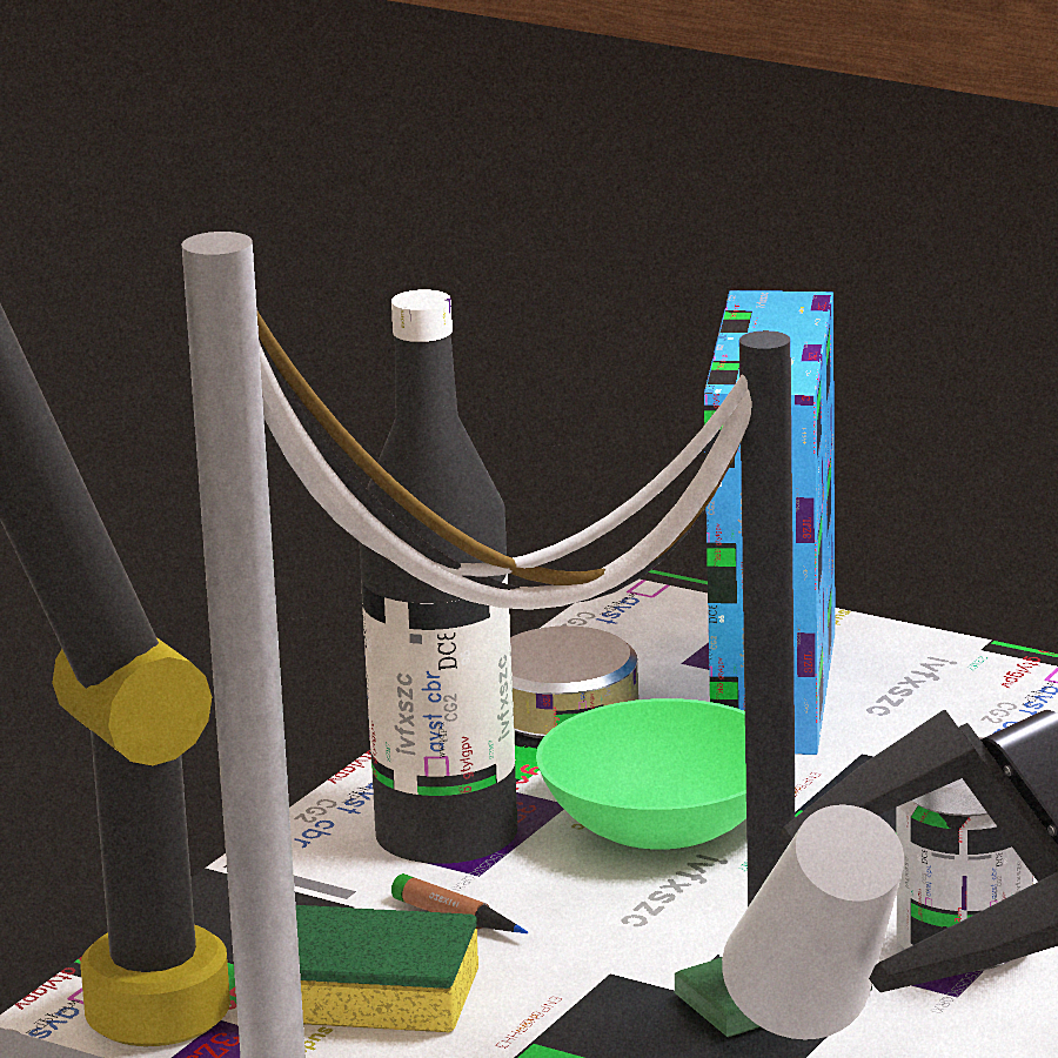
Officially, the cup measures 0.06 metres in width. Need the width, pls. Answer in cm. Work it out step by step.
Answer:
True size ≈ 6.0 cm, as given
So the width is 6.0 cm.
